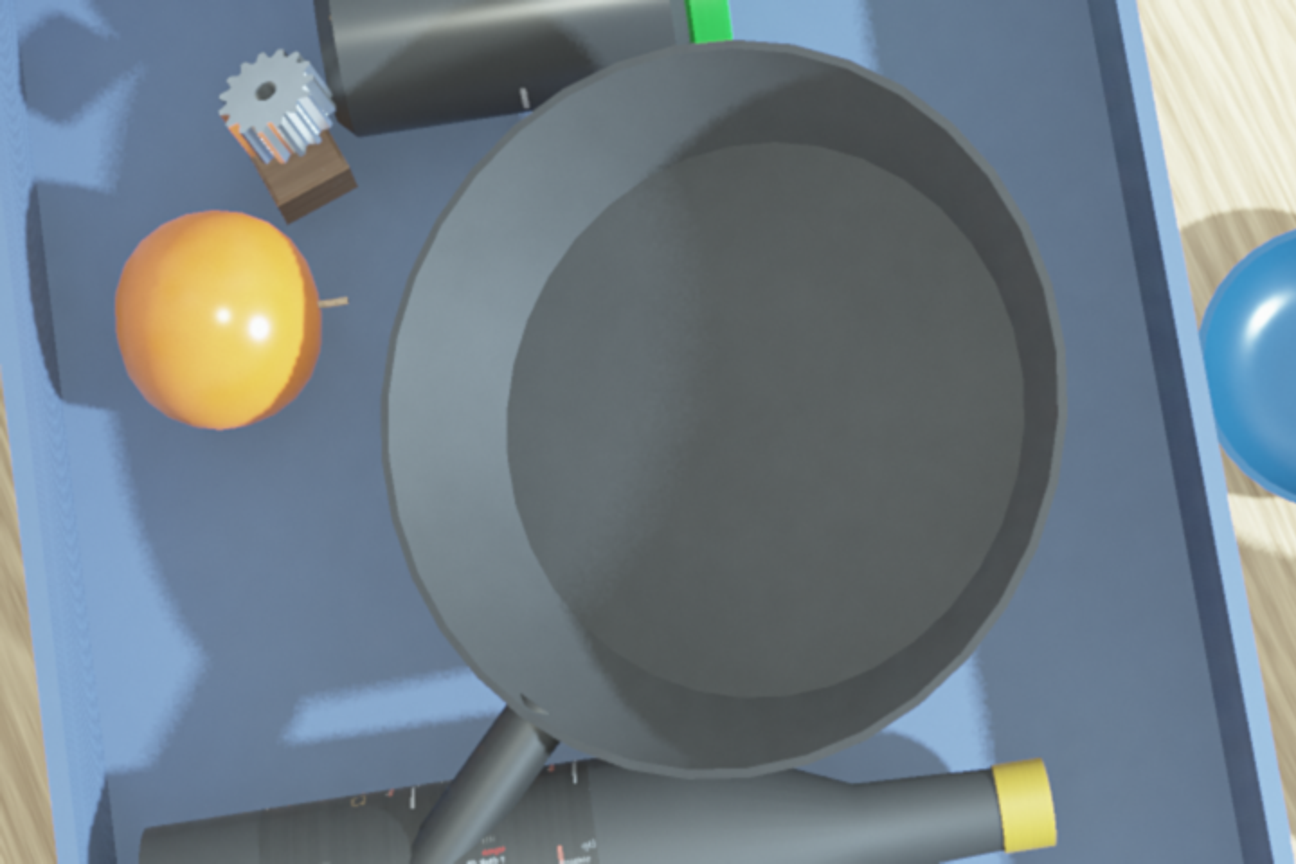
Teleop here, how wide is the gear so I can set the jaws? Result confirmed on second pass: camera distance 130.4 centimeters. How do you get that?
Depth ≈ 130.4 cm (from the question)
Endpoints: (237, 136), (317, 76)
Apparent size = sqrt((317 - 237)^2 + (136 - 76)^2) = 100 px
Focal length ≈ 3560 px
Actual size = depth * apparent size / focal length = 130.4 * 100 / 3560 = 3.7 cm
